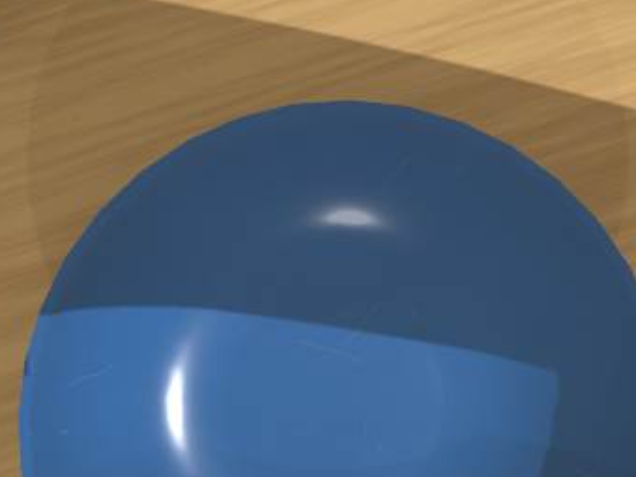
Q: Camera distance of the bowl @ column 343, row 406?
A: 24.8 centimetres
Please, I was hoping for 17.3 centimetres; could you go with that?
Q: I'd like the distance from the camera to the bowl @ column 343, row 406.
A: 24.8 centimetres
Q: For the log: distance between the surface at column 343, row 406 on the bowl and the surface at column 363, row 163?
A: 7.6 centimetres
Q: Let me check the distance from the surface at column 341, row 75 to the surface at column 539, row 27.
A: 6.5 centimetres
